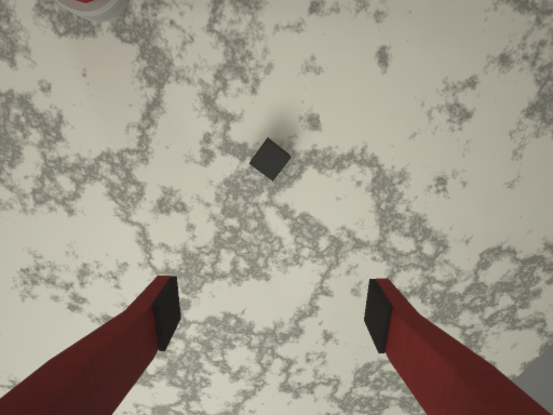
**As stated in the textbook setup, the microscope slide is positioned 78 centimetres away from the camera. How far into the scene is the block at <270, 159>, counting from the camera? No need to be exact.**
approx. 31 centimetres

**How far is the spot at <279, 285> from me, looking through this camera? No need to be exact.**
approx. 40 centimetres

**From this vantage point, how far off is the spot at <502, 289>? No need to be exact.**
approx. 40 centimetres

